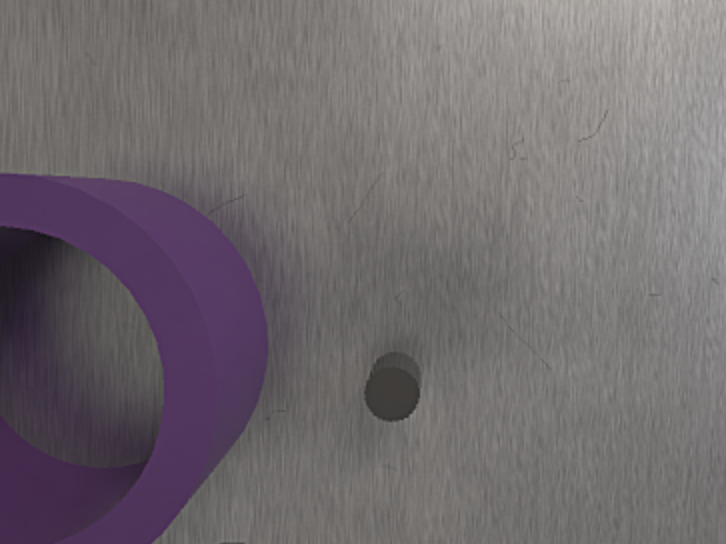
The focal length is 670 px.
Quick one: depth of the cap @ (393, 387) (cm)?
18.8

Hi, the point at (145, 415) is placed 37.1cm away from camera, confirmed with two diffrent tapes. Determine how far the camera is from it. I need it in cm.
37.1

